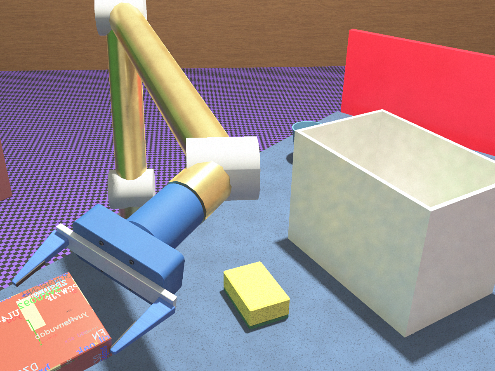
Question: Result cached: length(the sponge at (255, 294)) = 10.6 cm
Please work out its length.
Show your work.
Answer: True size = 10.6 cm (from the question)
No estimate is needed, so the answer is 10.6 cm.
